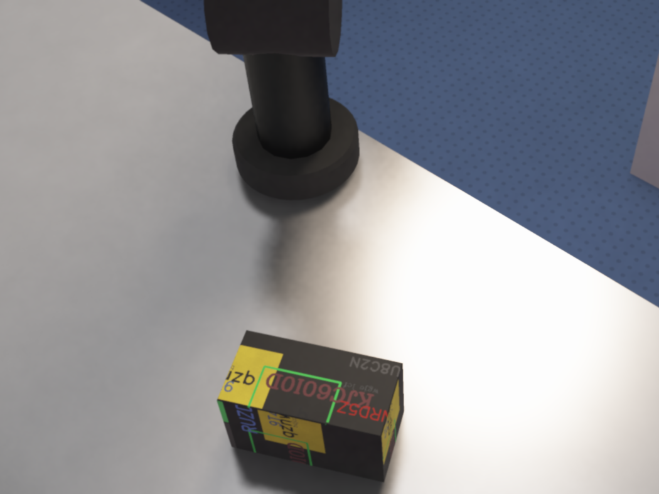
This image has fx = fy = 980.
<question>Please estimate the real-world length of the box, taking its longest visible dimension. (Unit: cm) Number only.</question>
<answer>14.2</answer>
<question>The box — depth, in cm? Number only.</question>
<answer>74.2</answer>
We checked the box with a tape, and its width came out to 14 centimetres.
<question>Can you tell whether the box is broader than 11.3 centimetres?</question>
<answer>Yes.</answer>
